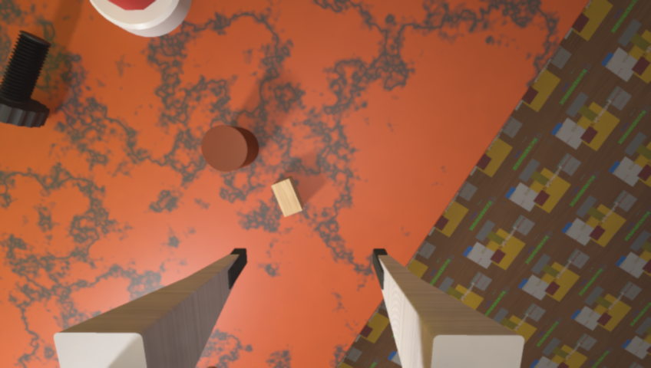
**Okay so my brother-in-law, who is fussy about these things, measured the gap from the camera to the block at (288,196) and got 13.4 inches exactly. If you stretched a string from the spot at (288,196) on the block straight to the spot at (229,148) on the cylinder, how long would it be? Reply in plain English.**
3.7 inches

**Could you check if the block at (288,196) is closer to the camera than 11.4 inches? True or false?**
false

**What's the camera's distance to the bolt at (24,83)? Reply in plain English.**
12.2 inches from the camera.

